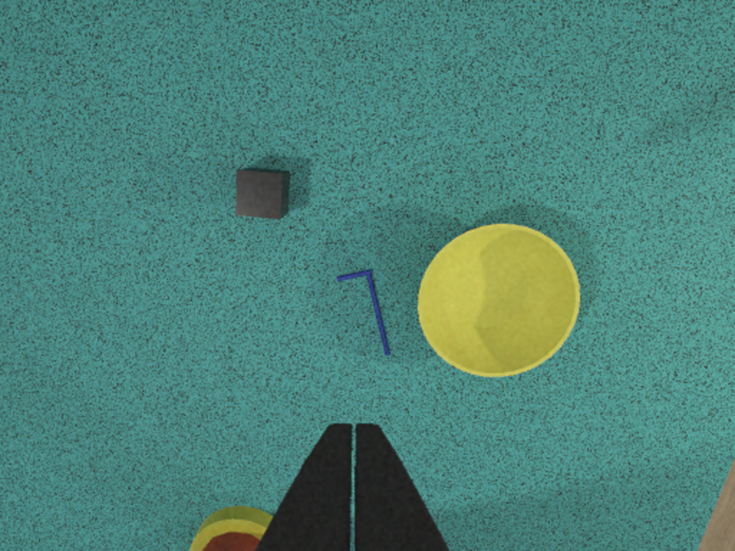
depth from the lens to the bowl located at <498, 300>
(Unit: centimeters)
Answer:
About 41 cm.
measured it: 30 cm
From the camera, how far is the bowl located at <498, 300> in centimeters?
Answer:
30 cm.
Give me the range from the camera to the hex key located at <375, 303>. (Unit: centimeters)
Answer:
About 30.3 cm.
